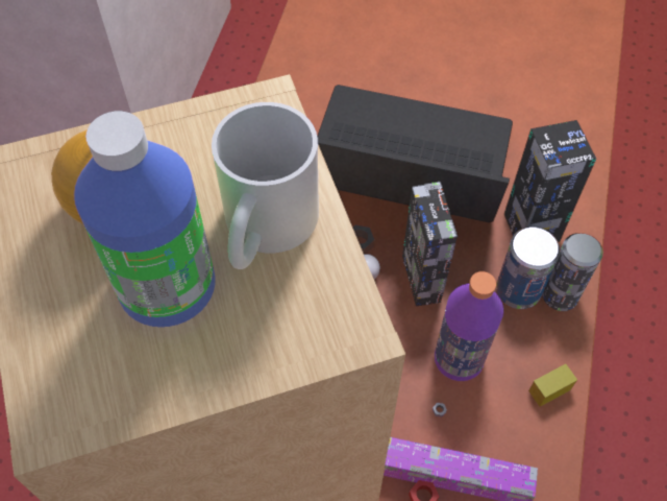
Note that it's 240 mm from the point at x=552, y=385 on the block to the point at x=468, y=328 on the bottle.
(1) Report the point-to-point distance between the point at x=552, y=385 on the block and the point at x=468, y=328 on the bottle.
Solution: 240 mm
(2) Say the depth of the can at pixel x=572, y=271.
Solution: 1521 mm
